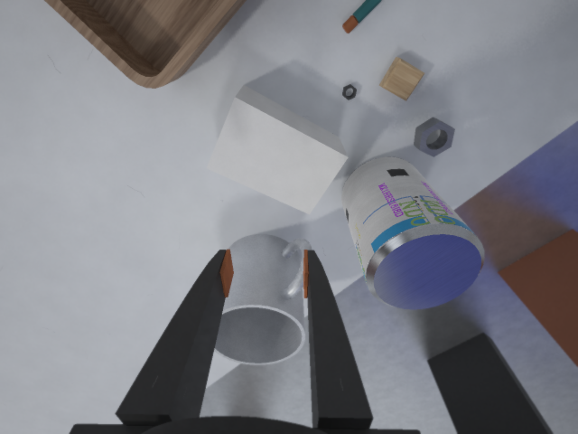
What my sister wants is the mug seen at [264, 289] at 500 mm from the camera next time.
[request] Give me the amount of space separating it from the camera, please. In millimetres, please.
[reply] 238 mm
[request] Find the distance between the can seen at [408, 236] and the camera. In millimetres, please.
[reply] 166 mm
